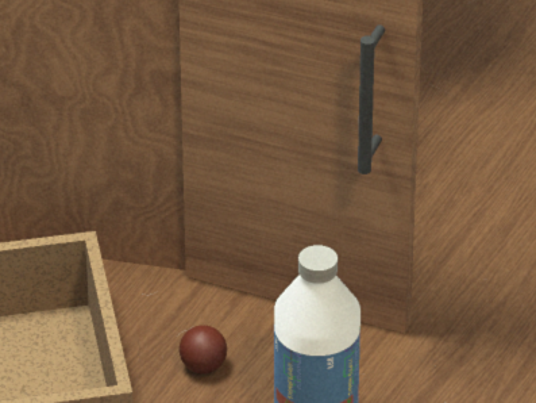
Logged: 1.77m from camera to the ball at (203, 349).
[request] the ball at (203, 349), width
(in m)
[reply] 0.03m wide.
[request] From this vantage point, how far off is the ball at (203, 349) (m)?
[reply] It's 1.77m away.
